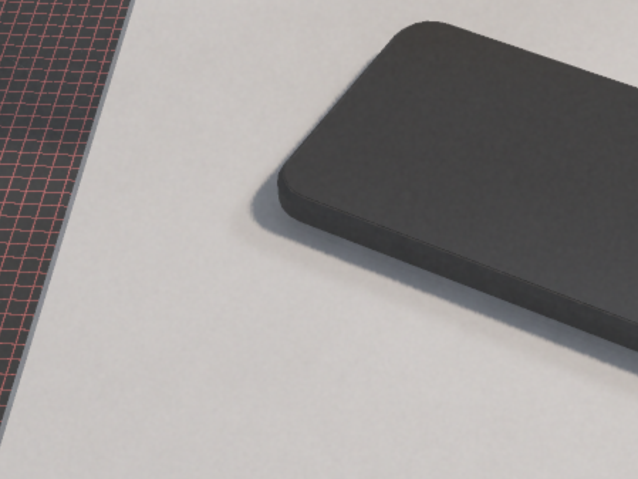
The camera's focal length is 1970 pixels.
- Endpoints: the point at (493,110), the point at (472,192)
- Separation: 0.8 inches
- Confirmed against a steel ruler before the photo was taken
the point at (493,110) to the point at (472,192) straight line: 0.8 inches
